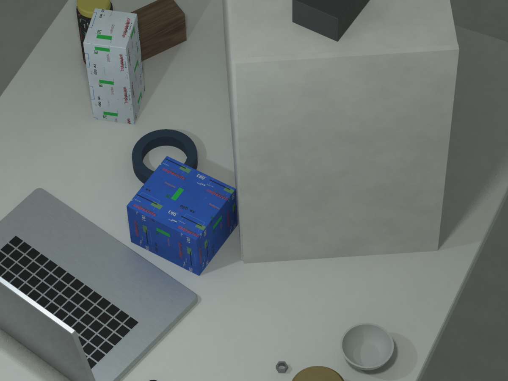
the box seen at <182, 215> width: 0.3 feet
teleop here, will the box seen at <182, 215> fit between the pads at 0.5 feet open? yes
